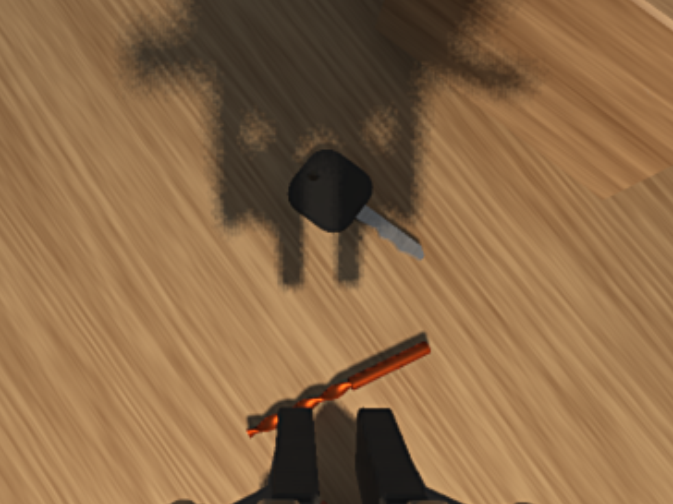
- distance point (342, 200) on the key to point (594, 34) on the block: 8.6 centimeters
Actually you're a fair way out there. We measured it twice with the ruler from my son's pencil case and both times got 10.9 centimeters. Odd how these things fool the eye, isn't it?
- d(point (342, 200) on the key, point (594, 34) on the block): 10.9 centimeters
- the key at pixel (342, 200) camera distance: 22.3 centimeters
